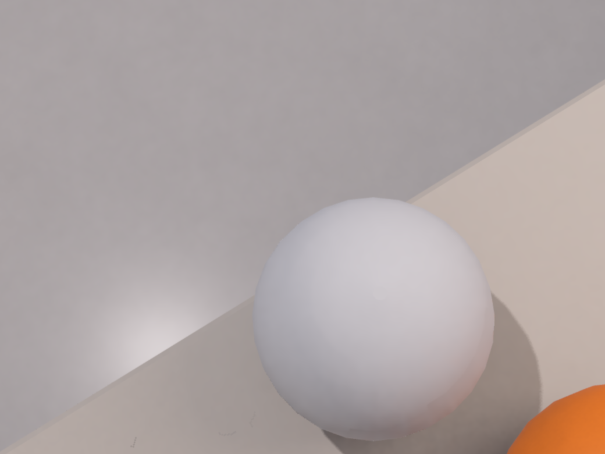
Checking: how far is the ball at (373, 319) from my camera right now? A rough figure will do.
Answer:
Somewhere near 22 cm.
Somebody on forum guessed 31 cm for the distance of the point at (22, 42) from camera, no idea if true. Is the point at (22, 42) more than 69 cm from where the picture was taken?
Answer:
Yes
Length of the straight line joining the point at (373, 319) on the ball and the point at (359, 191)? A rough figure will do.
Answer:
Looks like 88 cm.
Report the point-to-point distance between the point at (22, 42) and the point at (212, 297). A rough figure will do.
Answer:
Estimated: 42 cm.
